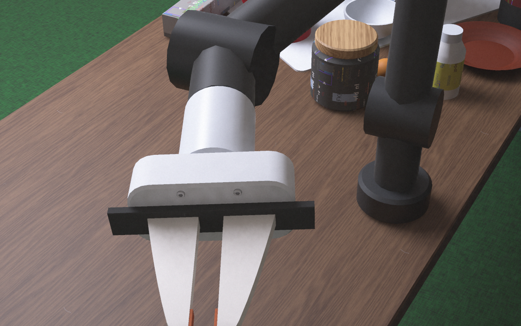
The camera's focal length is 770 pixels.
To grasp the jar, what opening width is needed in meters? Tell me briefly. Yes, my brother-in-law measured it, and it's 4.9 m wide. I think there's been a mix-up: it looks like 0.086 m, not 4.9 m.
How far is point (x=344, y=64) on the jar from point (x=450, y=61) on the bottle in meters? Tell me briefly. About 0.147 m.
